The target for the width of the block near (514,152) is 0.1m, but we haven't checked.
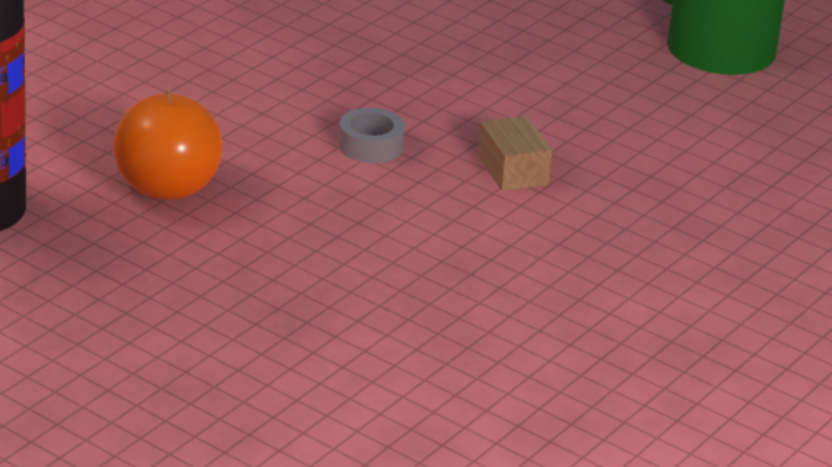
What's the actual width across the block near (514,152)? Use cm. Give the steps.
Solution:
Distance ≈ 192.6 cm
Edges: (479, 157), (549, 148)
Size in pixels = √((549 - 479)² + (157 - 148)²) = 71 px
Focal length ≈ 2670 px
Physical size = distance × size in pixels / focal length = 192.6 × 71 / 2670 = 5.1 cm
